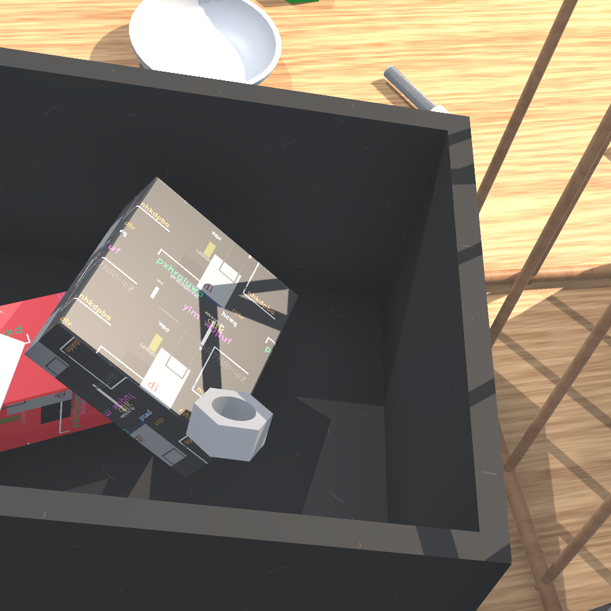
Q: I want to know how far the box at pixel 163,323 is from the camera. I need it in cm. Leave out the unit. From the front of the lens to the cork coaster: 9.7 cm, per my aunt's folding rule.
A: 47
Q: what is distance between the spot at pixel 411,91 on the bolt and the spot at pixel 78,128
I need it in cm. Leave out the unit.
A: 23
